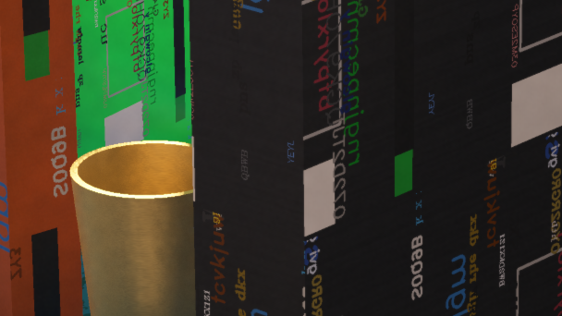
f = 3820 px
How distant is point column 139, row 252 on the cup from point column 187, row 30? approx. 29 centimeters
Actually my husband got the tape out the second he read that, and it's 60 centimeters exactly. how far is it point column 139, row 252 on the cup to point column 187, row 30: 60 centimeters
